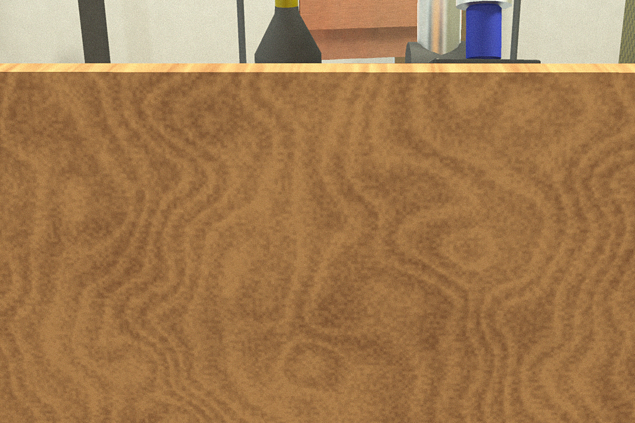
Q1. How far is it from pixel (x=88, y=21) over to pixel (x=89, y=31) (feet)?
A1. 0.1 ft.

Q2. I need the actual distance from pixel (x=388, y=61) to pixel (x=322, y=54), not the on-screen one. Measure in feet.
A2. 8.7 ft.

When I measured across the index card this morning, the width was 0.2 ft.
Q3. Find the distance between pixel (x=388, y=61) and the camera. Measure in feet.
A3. 13.9 ft.

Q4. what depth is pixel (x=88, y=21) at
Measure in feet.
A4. 10.5 ft.

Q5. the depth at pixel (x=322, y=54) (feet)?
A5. 5.4 ft.

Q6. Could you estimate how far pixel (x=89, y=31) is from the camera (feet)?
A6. 10.5 ft.

